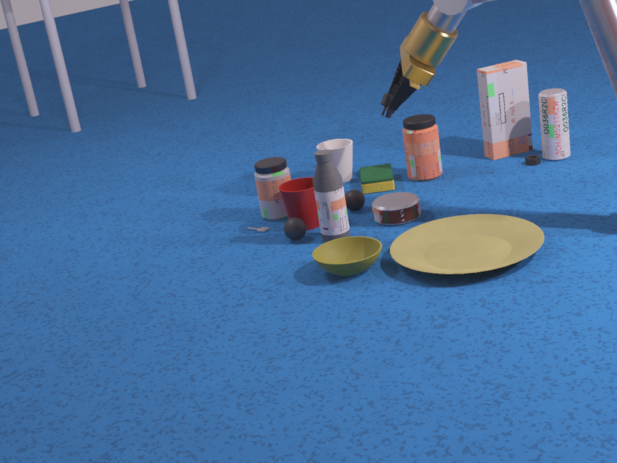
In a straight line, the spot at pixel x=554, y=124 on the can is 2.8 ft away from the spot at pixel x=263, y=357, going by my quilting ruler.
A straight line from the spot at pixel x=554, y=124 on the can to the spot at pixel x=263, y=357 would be 2.8 ft long.
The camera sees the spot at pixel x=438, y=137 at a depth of 6.2 ft.
